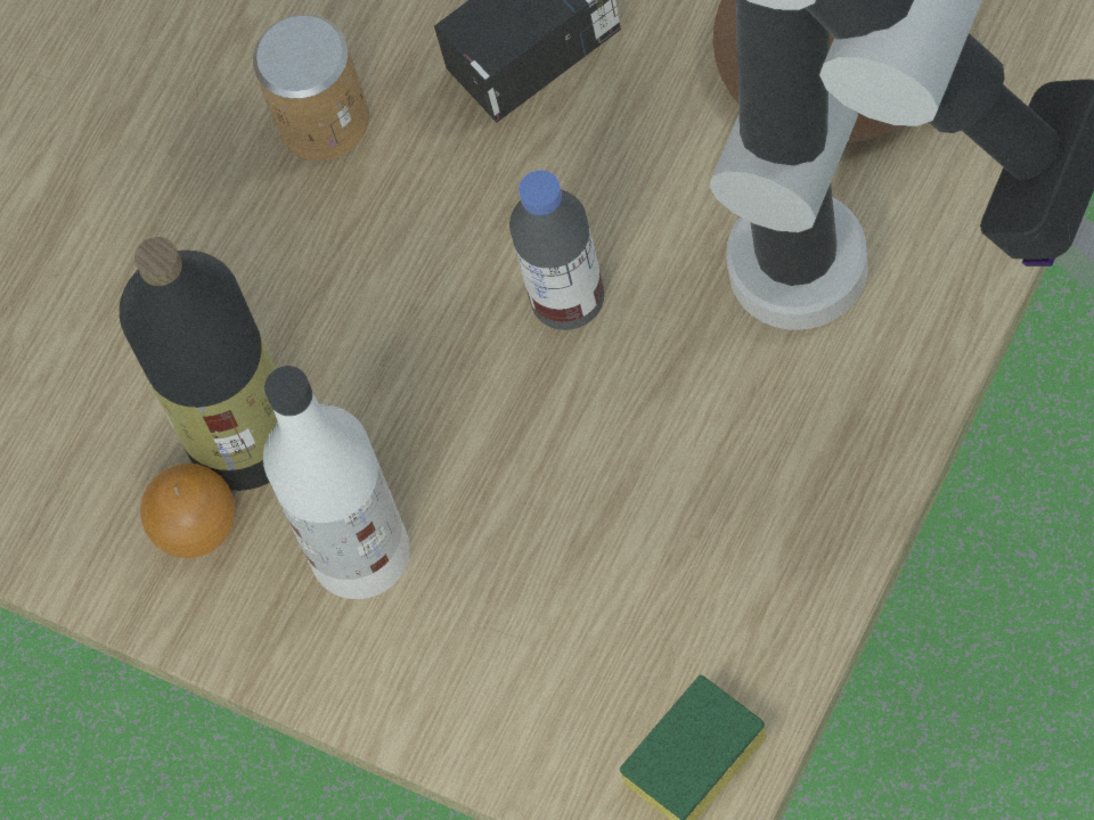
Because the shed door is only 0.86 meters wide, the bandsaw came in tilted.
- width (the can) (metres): 0.07
